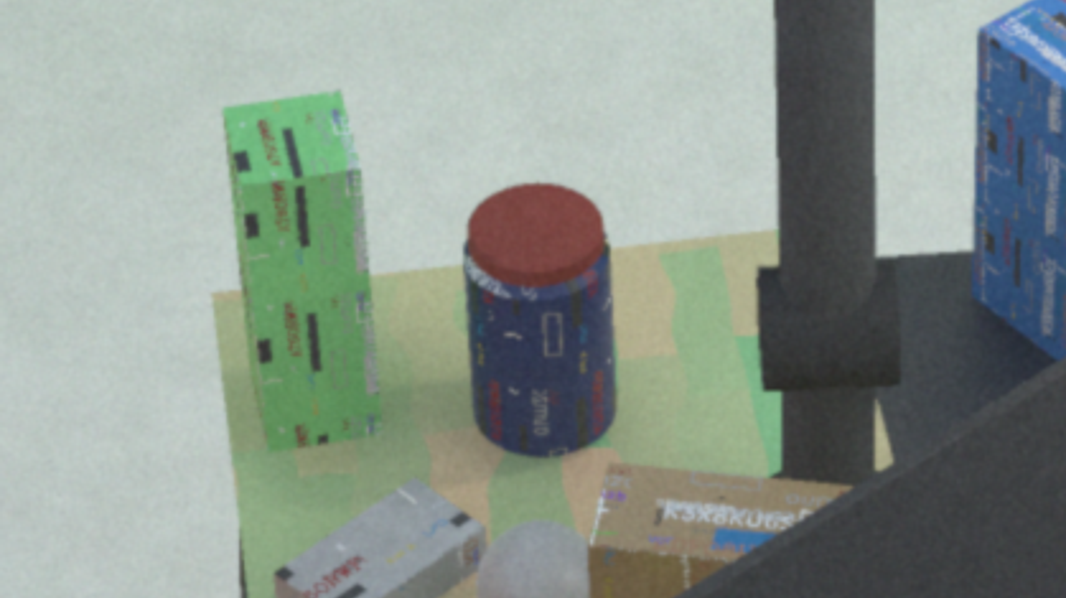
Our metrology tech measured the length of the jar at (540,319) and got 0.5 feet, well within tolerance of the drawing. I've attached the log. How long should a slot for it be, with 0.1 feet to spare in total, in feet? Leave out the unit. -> 0.6
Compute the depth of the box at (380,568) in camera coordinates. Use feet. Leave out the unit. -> 8.9
